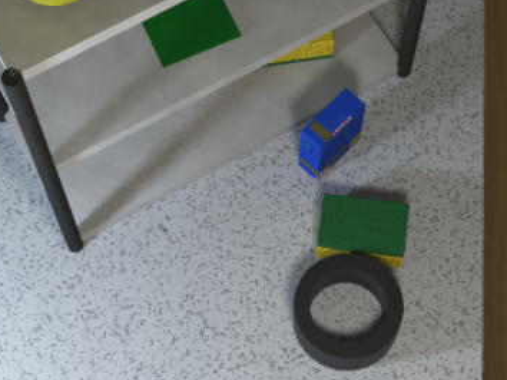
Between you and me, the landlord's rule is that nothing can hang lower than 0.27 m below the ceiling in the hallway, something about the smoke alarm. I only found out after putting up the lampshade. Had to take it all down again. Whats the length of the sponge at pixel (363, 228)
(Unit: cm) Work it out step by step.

Depth ≈ 136.1 cm
Edges: (319, 224), (406, 236)
Size in pixels = √((406 − 319)² + (236 − 224)²) = 88 px
Focal length ≈ 1360 px
Actual size = depth × size in pixels / focal length = 136.1 × 88 / 1360 = 8.8 cm
